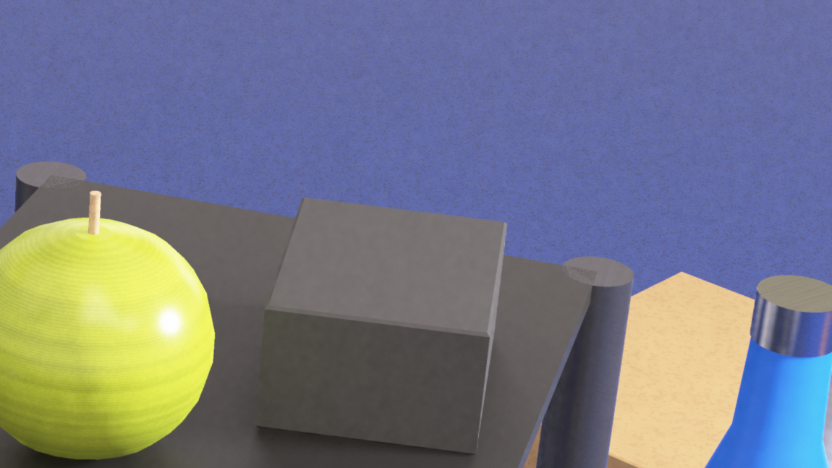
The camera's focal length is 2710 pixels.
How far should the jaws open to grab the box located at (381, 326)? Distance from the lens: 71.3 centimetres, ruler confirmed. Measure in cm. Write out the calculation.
Distance ≈ 71.3 cm, as given
Edges: (265, 310), (492, 338)
Size in the image = √((492 - 265)² + (338 - 310)²) = 229 px
Physical size = distance · size in the image / focal length = 71.3 · 229 / 2710 = 6.0 cm
